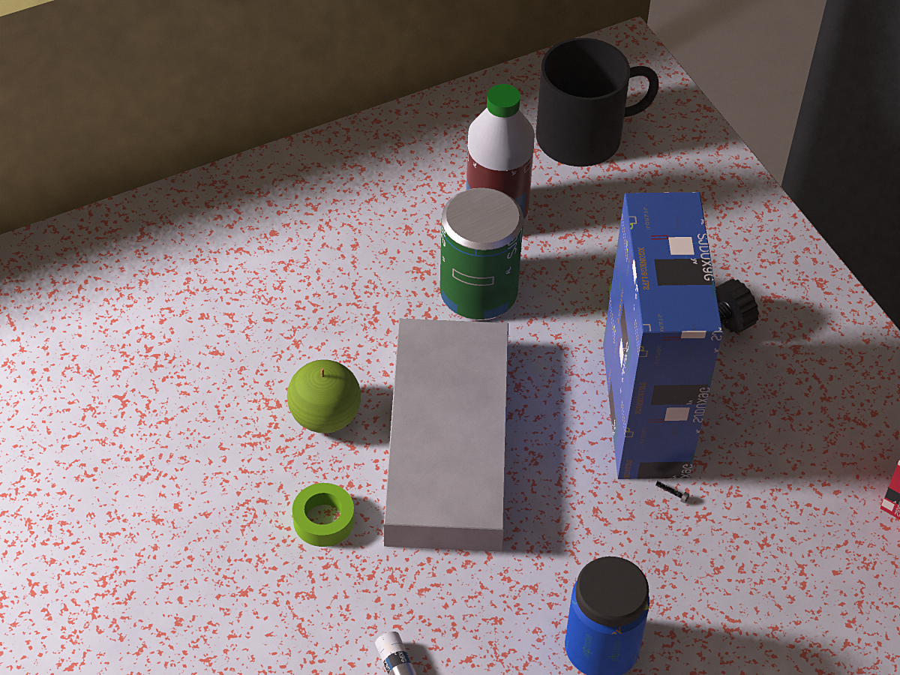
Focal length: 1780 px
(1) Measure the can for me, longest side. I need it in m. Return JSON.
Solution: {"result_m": 0.13}
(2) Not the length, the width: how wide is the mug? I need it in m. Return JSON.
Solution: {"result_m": 0.1}
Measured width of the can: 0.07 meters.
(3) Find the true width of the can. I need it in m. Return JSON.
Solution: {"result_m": 0.07}
